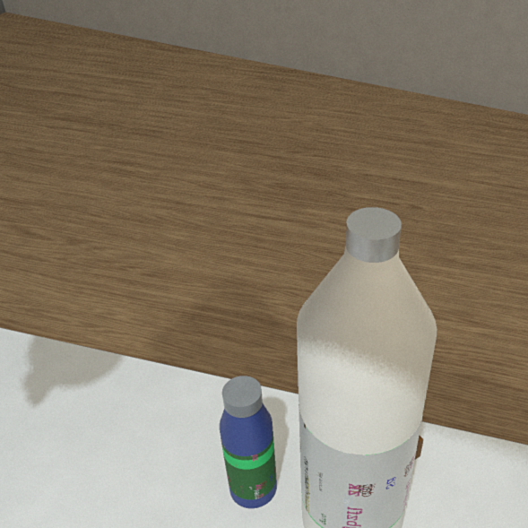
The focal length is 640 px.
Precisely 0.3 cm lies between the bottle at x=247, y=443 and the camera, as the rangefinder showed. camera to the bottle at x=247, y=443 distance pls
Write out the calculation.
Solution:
0.3 cm can't be right, so I'll go by the picture.
Real size ≈ 4.1 cm
Opposite edges: (221, 444), (273, 439)
Size in the image = √((273 - 221)² + (444 - 439)²) = 52 px
Depth = focal length · real size / size in the image = 640 · 4.1 / 52 = 50.5 cm
